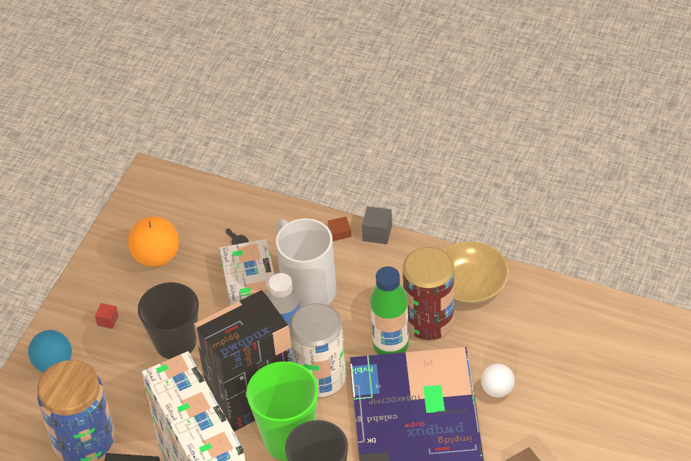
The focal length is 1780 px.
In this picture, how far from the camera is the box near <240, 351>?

2.16 m.

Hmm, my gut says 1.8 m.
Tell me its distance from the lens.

2.16 m.

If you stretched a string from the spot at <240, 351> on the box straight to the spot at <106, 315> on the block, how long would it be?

0.29 m.

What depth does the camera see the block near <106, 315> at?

2.37 m.

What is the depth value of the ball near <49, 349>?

2.3 m.

